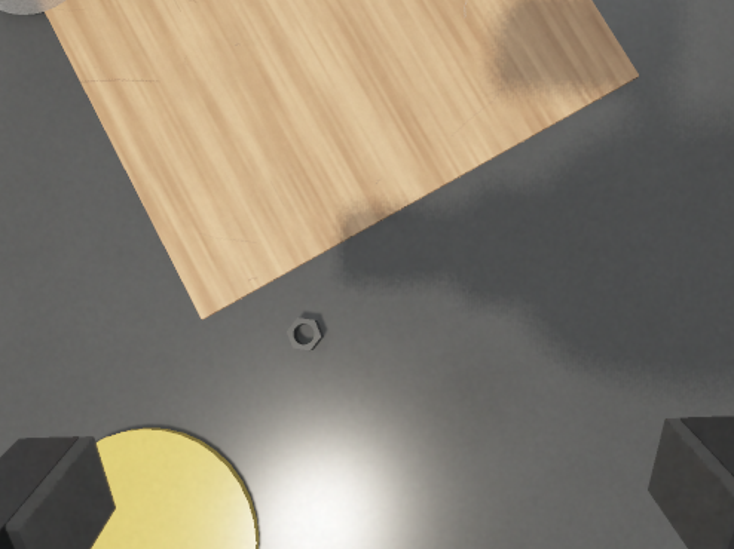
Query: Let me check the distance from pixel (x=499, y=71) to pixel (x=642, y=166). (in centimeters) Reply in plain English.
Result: Estimated: 7.3 centimeters.
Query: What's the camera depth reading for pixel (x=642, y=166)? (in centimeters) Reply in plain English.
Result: I'd say 21 centimeters.
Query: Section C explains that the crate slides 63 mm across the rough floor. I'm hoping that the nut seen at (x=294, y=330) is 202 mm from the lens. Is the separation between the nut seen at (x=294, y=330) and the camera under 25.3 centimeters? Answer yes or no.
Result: yes
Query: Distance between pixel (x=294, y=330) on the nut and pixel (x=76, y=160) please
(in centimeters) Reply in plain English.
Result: I get 12.9 centimeters.
